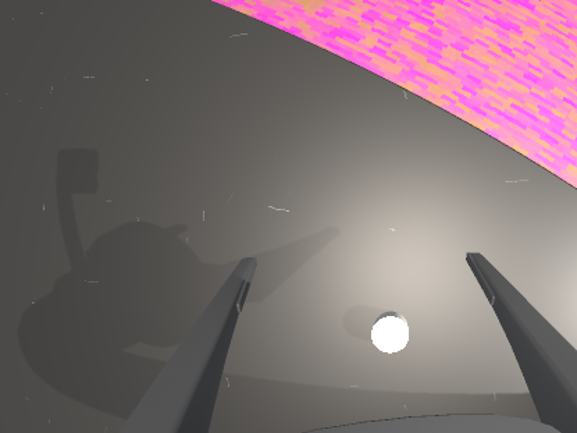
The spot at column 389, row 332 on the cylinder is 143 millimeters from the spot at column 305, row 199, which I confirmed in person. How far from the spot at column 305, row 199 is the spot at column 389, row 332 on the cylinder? 143 millimeters
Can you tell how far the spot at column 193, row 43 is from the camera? 422 millimeters
